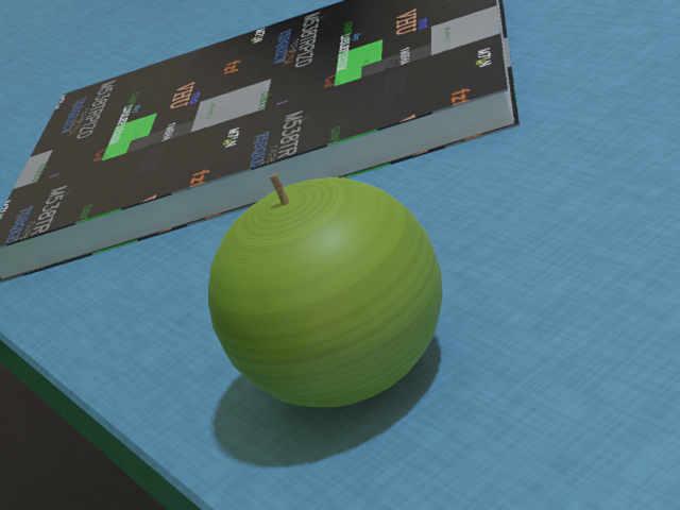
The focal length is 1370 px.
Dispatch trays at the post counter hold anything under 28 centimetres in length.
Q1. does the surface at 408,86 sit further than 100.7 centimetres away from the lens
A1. no

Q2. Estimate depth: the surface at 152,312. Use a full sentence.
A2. Seen from the camera, the surface at 152,312 lies at a depth of 53.3 centimetres.

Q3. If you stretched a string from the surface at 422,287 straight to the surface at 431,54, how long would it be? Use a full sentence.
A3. Measured in 3D, the distance from the surface at 422,287 to the surface at 431,54 is 21.6 centimetres.

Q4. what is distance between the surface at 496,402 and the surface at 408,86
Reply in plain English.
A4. Straight-line distance, the surface at 496,402 to the surface at 408,86: 20.8 centimetres.

